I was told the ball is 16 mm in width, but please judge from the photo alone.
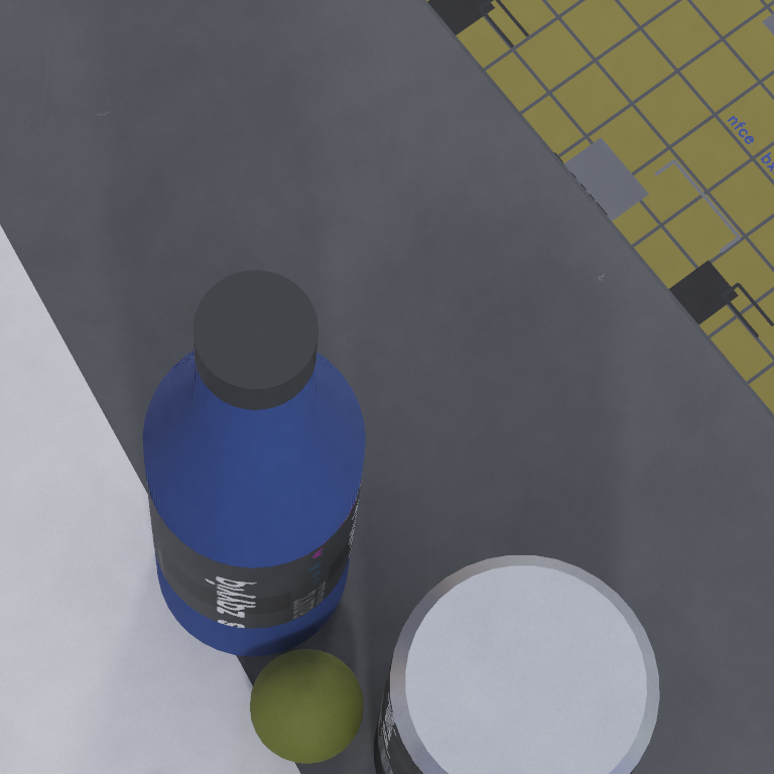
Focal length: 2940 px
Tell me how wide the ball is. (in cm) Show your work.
Distance from the camera ≈ 88.4 cm
Edge pixels: (250, 706), (363, 706)
Size in pixels = 363 − 250 = 113 px
Real size = distance from the camera × size in pixels ÷ focal length = 88.4 × 113 ÷ 2940 = 3.4 cm
